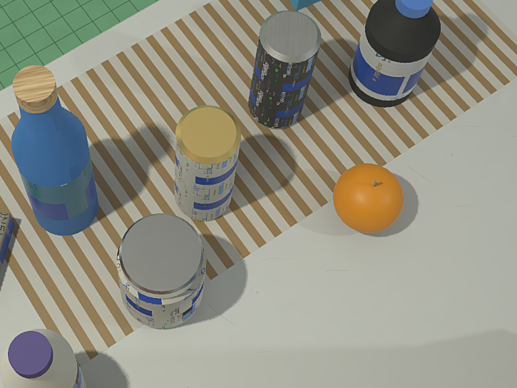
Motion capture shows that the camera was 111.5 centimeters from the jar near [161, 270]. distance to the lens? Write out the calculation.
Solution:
Distance = 111.5 cm (your figure)
Answer: 111.5 cm
